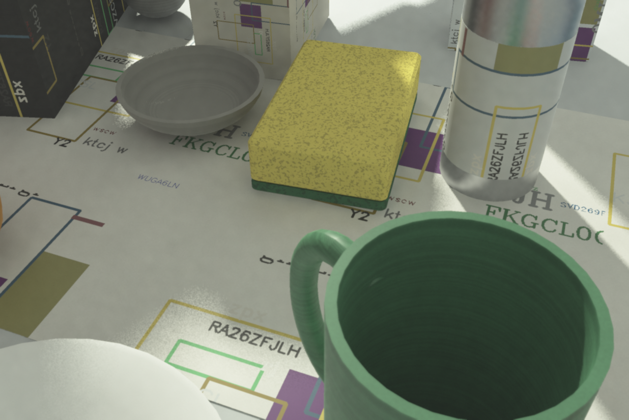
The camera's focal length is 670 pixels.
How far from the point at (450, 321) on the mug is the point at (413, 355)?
2.1 centimeters

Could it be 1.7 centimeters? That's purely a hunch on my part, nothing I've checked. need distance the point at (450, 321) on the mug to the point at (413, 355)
2.1 centimeters

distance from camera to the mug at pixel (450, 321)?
21.2 centimeters

